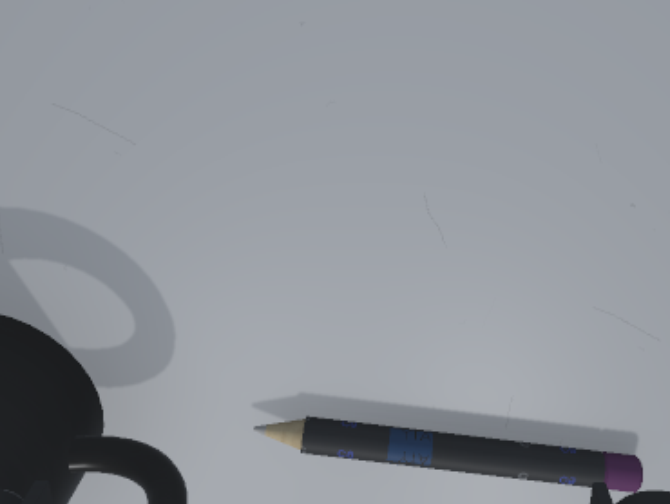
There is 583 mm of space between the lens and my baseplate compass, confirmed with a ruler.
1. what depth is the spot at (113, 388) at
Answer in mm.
233 mm
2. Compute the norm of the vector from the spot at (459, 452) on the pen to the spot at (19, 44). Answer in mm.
159 mm
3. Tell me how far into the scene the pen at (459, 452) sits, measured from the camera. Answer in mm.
220 mm
